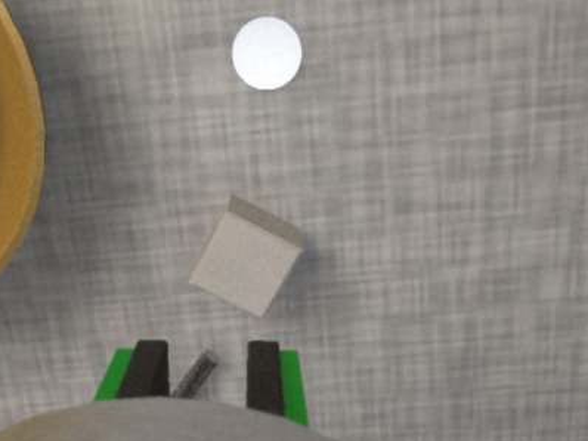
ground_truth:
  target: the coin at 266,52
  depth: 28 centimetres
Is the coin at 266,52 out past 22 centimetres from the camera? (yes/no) Yes.
